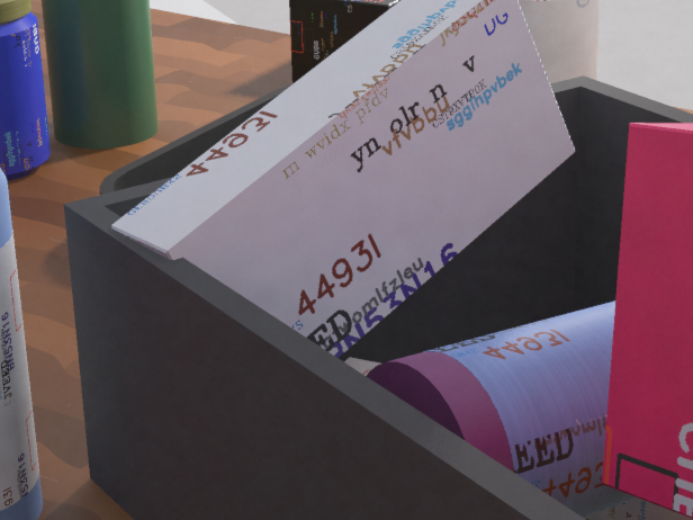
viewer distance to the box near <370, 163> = 0.631 m
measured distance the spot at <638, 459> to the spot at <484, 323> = 0.323 m
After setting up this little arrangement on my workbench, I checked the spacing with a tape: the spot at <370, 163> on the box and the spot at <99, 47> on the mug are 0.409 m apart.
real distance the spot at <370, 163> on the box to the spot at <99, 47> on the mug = 0.409 m
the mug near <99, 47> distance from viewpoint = 0.957 m
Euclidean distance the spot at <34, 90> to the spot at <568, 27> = 0.305 m
